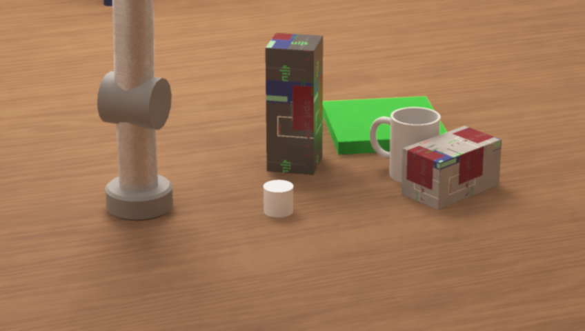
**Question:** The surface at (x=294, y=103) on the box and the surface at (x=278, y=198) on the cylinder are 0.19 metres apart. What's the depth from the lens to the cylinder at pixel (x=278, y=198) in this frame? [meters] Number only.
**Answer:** 2.26

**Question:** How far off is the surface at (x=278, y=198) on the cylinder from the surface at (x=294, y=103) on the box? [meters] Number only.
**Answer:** 0.19

